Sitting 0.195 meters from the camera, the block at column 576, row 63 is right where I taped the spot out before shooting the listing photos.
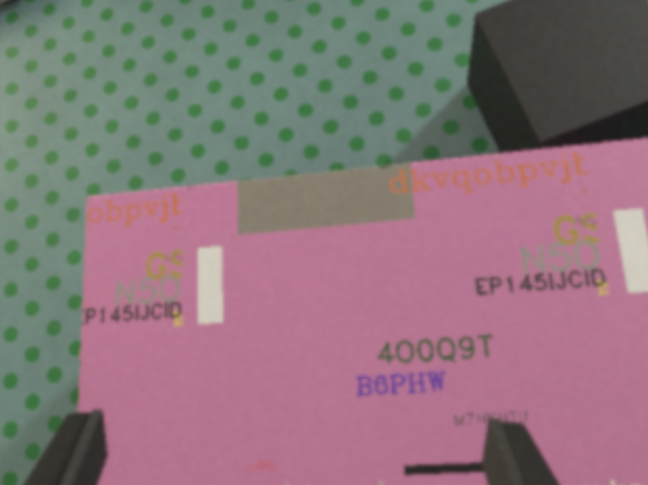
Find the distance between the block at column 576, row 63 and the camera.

0.195 meters.

